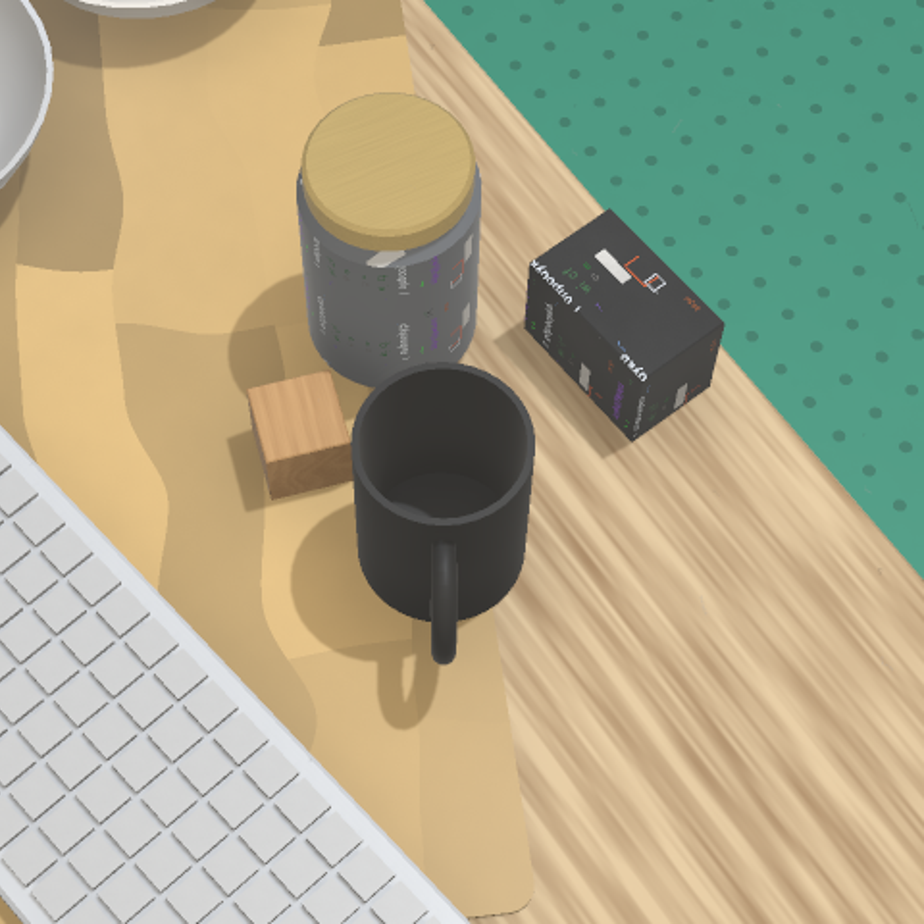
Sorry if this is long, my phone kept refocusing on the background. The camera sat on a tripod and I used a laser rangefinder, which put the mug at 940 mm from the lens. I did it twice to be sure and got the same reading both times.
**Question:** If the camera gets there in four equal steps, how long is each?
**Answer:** 235 mm

